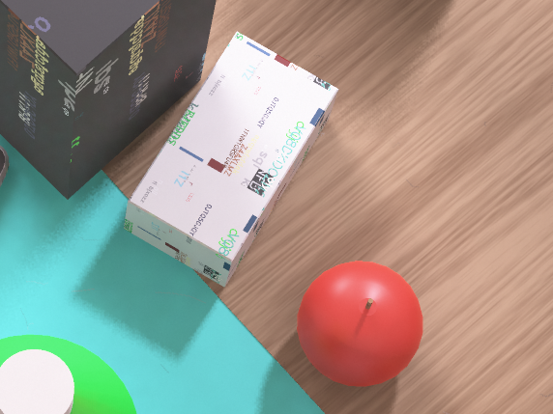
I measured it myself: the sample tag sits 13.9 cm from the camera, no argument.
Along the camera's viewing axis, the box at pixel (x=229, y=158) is 127.8 cm out.
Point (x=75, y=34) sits 115.5 cm from the camera.
